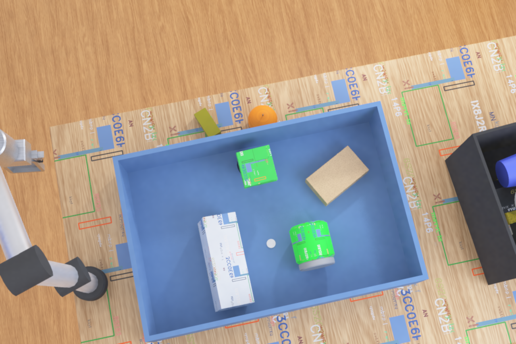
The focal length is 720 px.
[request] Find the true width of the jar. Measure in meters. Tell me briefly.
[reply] Just about 0.08 meters.
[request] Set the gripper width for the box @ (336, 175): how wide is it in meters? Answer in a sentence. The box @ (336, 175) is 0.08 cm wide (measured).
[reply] That 0.08 cm doesn't fit this picture. I'd estimate 0.08 meters.
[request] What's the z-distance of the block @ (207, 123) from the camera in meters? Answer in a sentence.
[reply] The camera is 1.67 meters from the block @ (207, 123).
